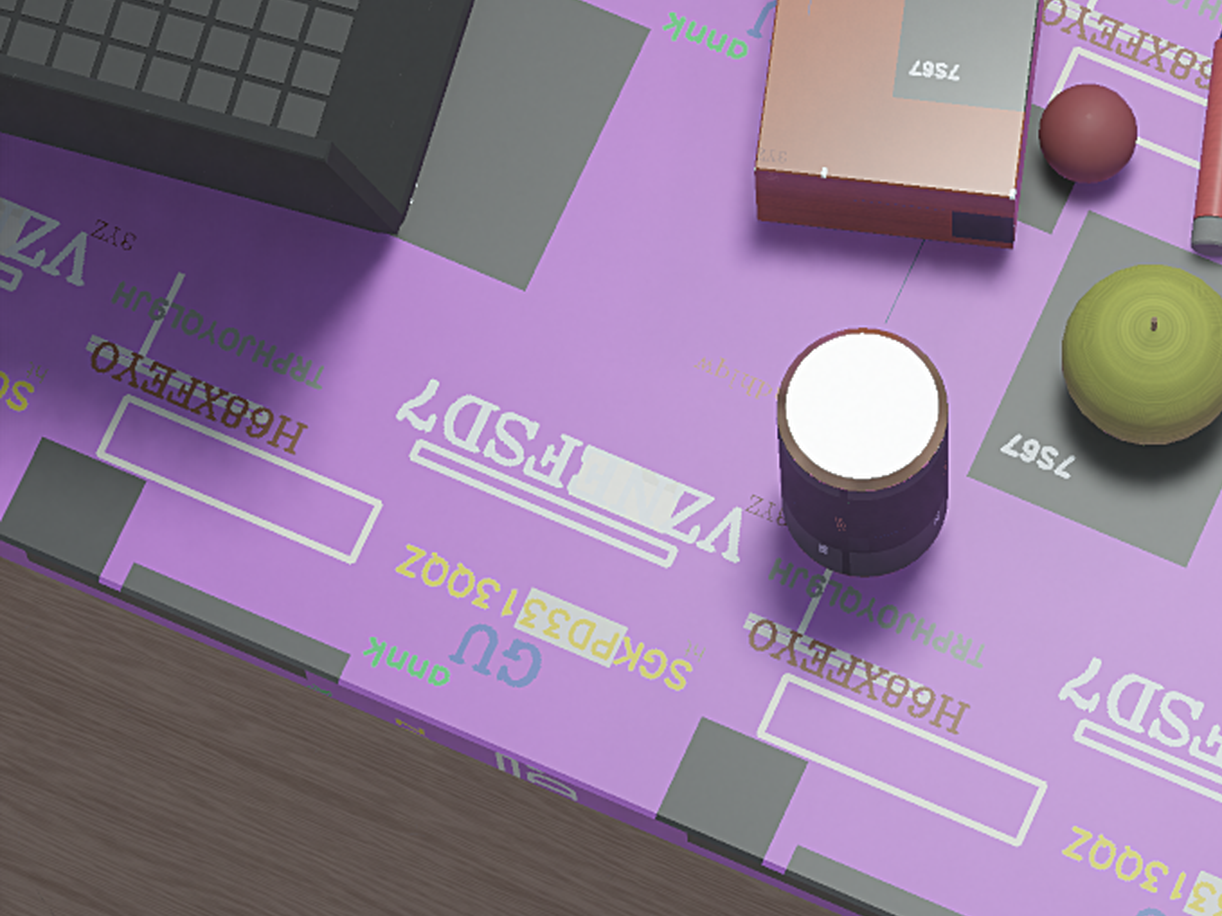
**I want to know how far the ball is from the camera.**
~3.22 m

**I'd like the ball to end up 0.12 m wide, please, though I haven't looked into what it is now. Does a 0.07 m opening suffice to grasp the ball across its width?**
Yes

